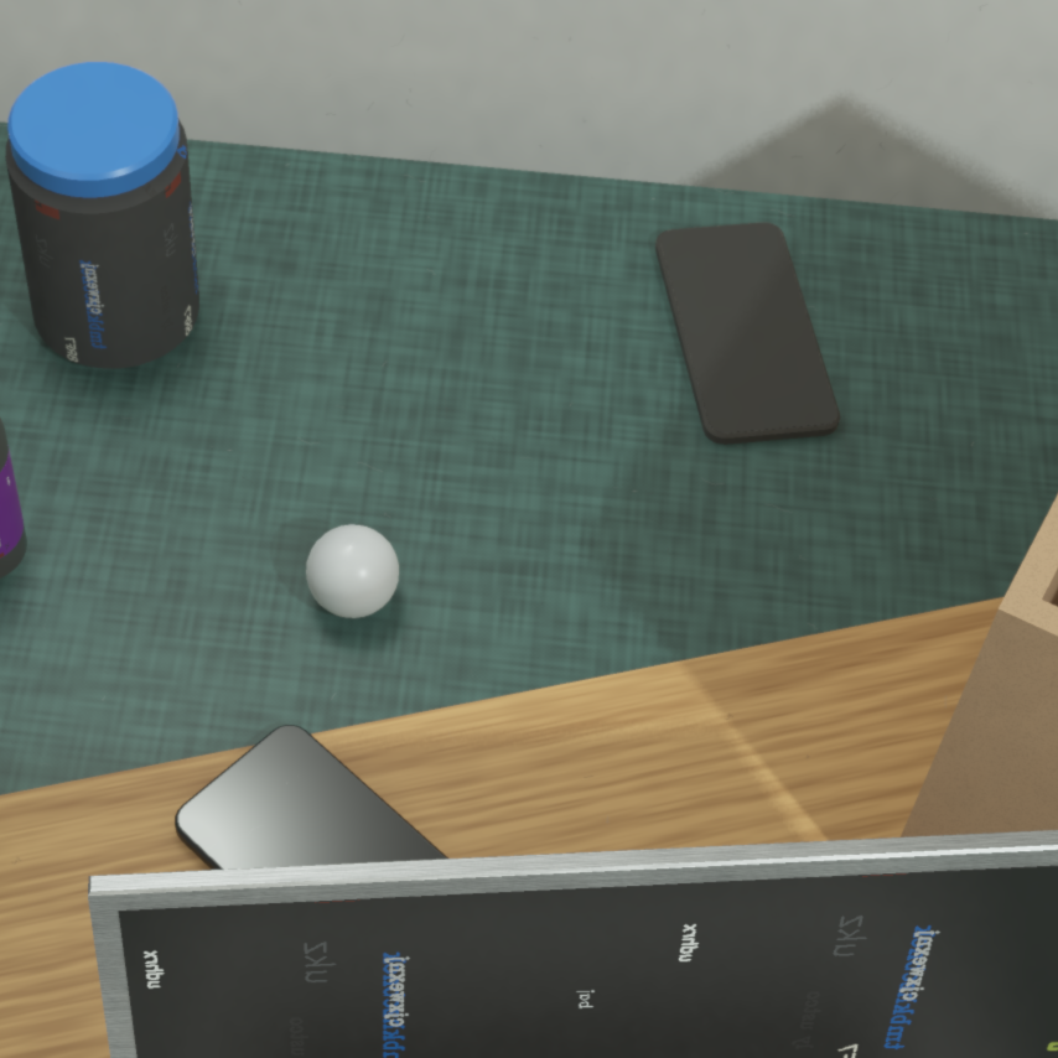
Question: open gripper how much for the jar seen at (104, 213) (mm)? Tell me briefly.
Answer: Roughly 83 mm.

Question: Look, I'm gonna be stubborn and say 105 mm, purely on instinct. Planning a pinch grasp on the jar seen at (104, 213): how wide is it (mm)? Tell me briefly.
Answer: Around 83 mm, I'd say.

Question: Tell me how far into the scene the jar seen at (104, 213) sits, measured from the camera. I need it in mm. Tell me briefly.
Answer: It's about 1014 mm away.

